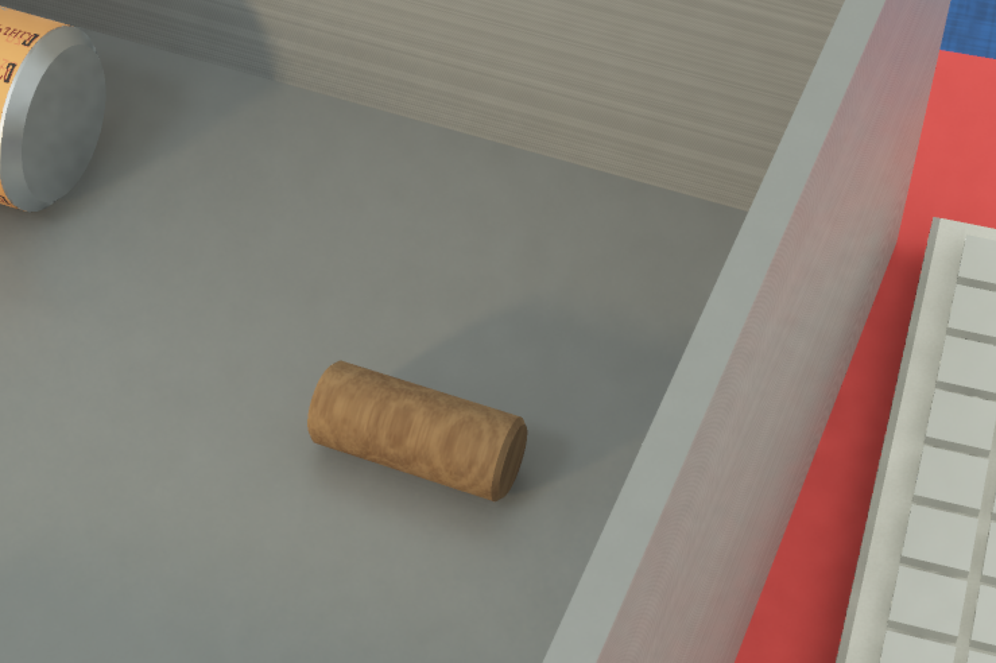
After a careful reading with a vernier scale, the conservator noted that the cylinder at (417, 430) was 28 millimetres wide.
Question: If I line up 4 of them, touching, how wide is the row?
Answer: 112 millimetres

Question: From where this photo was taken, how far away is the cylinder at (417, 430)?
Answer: roughly 656 millimetres

